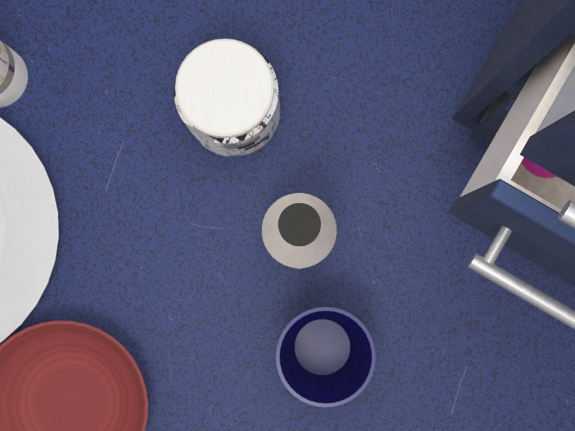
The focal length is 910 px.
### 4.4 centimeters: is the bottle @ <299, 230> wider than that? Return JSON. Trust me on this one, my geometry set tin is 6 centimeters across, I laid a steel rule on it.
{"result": true}

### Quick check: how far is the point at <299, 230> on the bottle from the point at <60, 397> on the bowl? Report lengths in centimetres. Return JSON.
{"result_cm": 35}

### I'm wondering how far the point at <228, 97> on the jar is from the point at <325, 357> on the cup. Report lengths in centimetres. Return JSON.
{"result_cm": 26.4}

